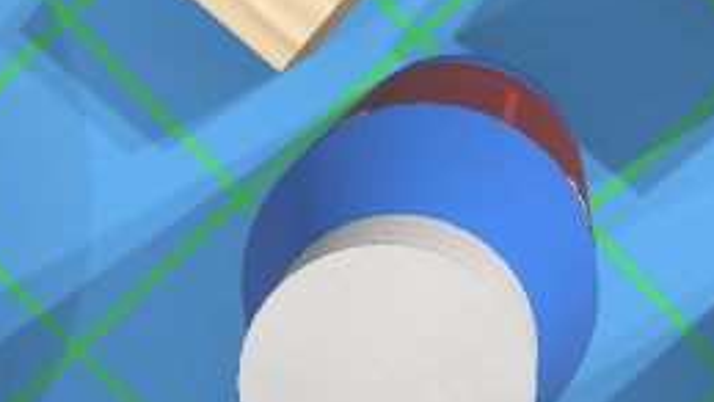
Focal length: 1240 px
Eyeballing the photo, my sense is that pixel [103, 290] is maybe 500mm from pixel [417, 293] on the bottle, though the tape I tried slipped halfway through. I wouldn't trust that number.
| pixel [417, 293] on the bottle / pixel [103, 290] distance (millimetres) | 134 |
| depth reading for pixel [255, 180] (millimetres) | 237 |
